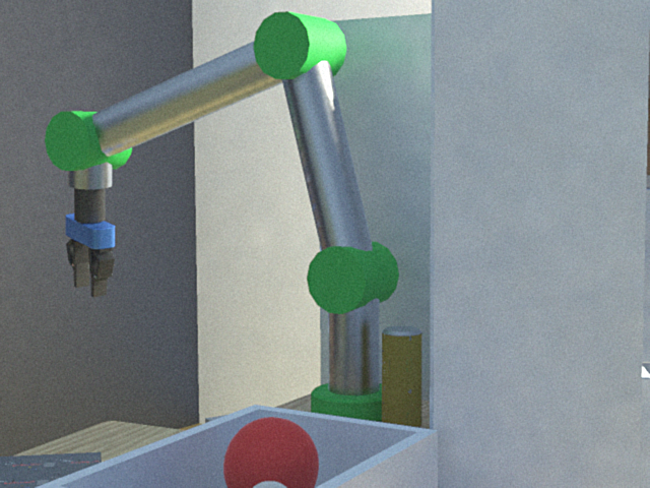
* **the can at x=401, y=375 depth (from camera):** 140 cm
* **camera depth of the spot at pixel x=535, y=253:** 95 cm
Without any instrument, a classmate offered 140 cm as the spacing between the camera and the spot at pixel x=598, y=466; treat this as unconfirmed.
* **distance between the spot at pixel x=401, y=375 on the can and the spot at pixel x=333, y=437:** 40 cm
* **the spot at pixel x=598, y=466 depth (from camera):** 96 cm
